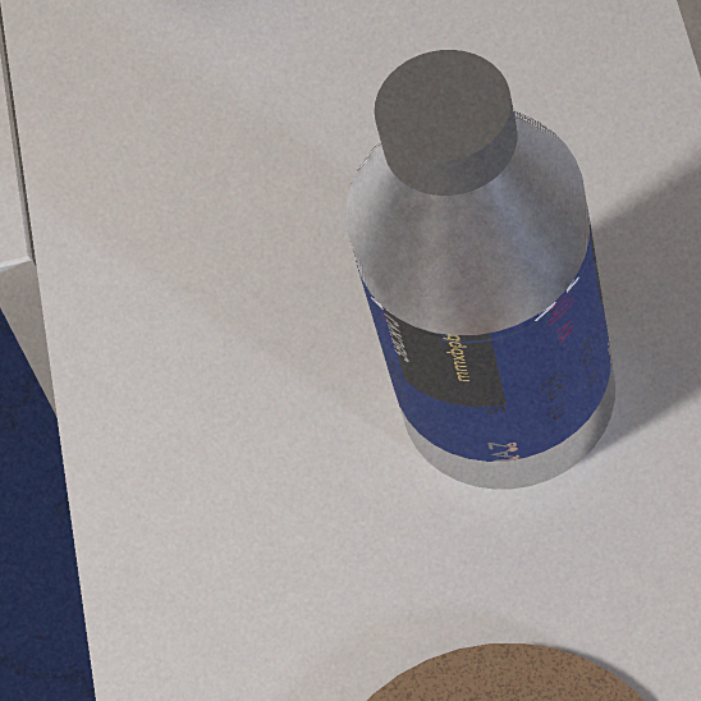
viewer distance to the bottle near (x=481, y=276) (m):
0.61
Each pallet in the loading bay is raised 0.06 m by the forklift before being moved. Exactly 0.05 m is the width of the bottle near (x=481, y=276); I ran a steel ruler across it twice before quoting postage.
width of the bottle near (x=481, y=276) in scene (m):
0.05
